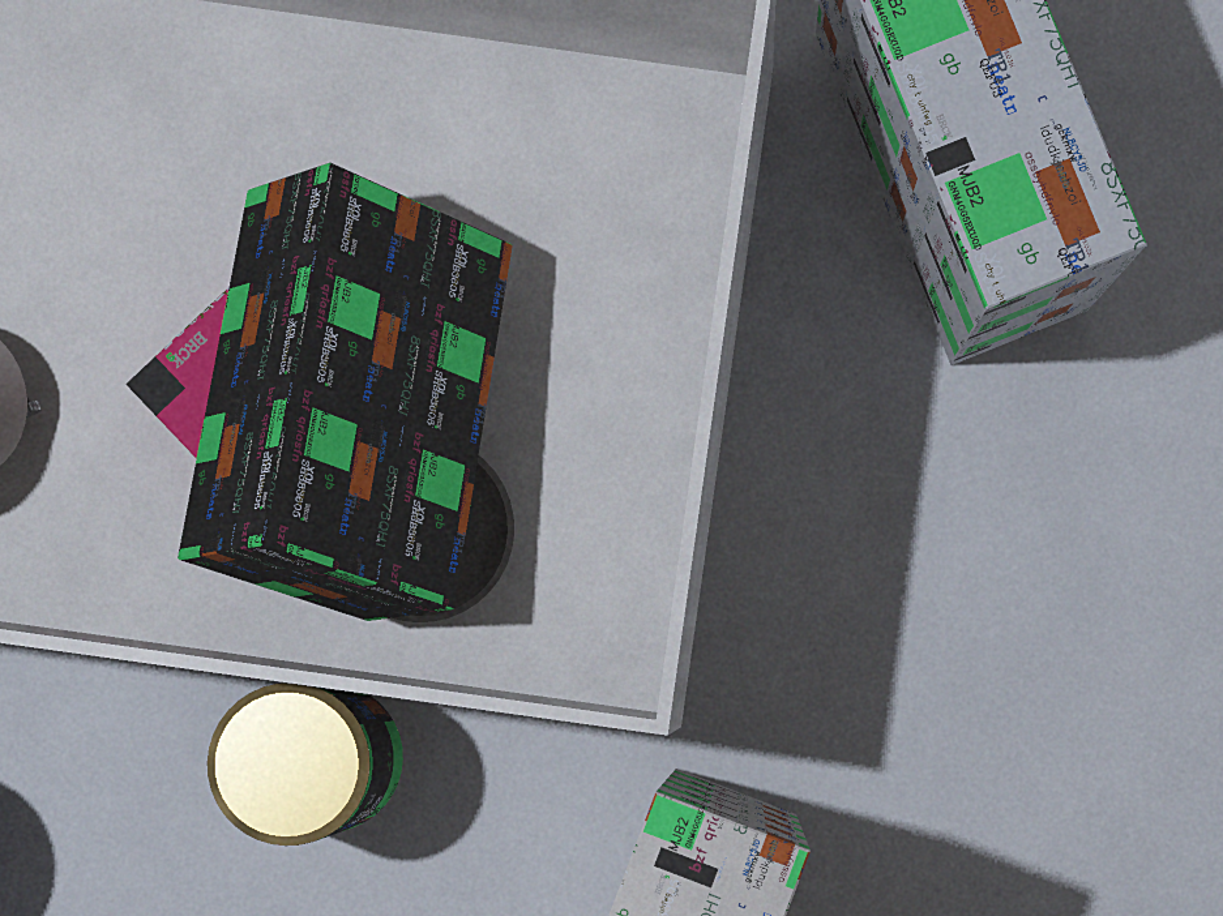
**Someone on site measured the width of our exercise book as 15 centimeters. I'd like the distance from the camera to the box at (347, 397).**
118 centimeters

